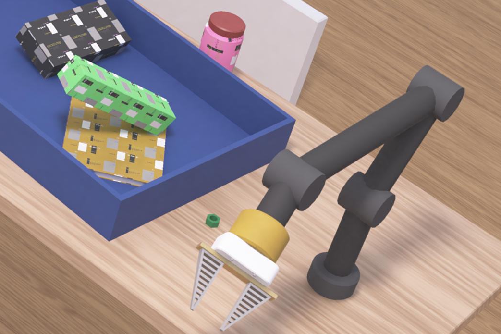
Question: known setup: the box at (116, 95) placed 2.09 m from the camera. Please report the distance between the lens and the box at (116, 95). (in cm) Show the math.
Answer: Distance = 209.0 cm, as given
Answer: 209.0 cm
